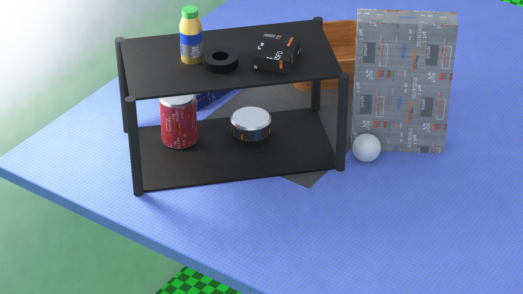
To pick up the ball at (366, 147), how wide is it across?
The width of the ball at (366, 147) is 0.06 metres.
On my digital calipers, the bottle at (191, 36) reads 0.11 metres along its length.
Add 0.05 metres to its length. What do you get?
It works out to 0.16 metres.
